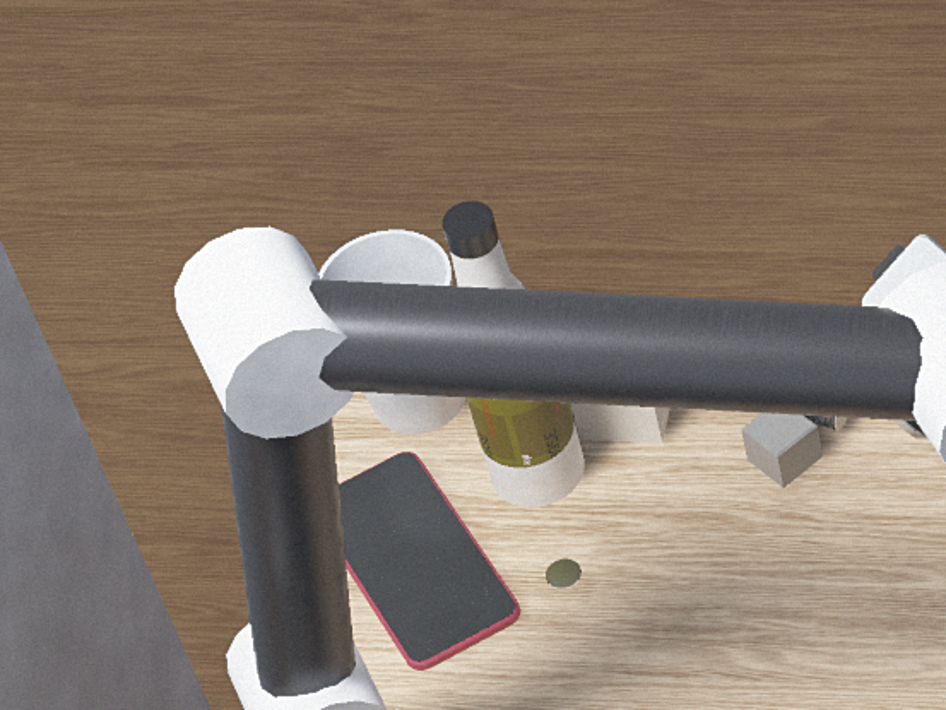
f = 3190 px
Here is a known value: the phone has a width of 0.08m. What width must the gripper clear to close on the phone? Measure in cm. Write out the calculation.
Real span = 8.0 cm (as stated)
So the width is 8.0 cm.
